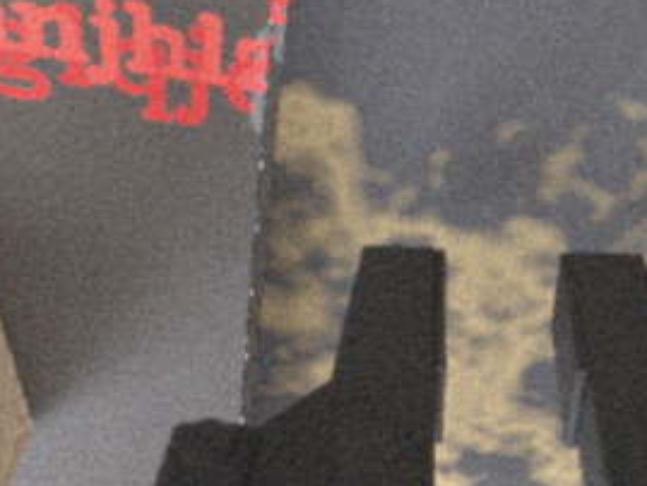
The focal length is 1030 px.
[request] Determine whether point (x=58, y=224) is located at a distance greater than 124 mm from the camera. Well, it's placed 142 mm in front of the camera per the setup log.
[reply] yes
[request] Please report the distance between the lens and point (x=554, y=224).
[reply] Depth: 153 mm.
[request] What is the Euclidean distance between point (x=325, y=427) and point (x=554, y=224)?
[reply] I get 55 mm.
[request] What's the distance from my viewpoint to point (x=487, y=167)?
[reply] 147 mm from the camera.
